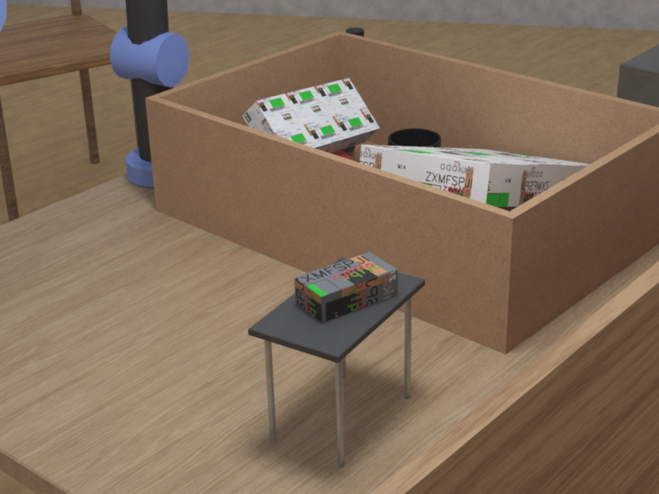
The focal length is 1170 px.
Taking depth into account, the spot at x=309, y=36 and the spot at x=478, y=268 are 3.54m apart.
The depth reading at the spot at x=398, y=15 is 4.89m.
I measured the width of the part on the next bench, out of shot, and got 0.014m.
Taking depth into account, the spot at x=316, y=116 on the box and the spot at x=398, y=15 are 3.4m apart.
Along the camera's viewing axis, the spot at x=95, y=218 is 1.66m out.
